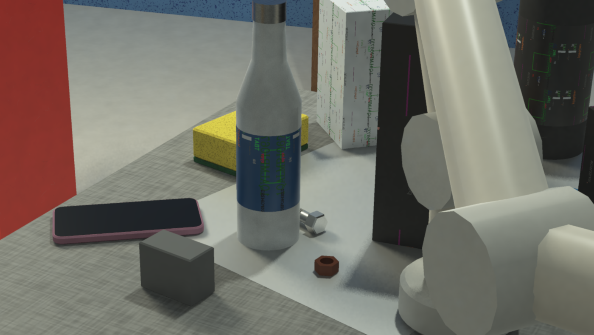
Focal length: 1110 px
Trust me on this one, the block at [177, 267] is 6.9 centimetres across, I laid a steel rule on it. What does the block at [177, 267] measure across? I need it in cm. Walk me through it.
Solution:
Actual size = 6.9 cm (from the question)
Answer: 6.9 cm
